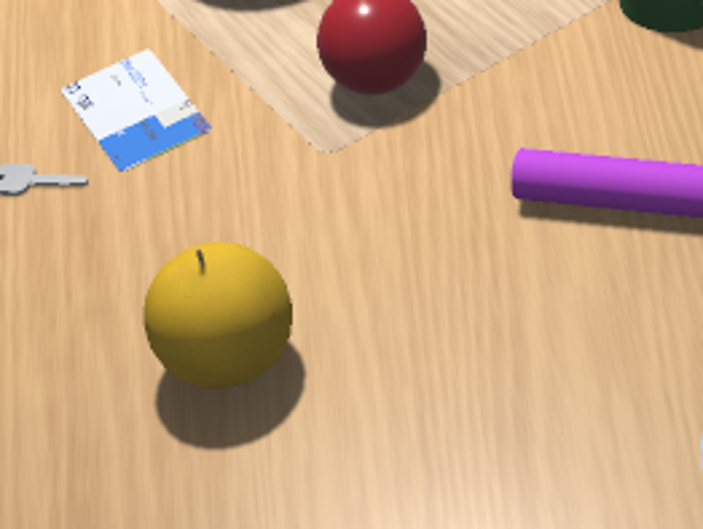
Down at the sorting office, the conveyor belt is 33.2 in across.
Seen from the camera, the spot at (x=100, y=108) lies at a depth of 54 in.
